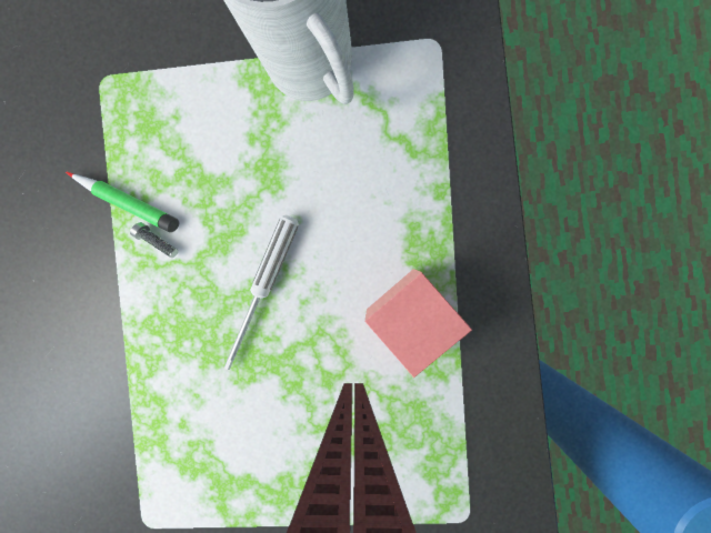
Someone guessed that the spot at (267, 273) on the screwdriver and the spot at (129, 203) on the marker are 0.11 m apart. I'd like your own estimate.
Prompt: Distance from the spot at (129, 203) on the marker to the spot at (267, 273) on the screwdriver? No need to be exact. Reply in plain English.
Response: Approximately 0.14 m.

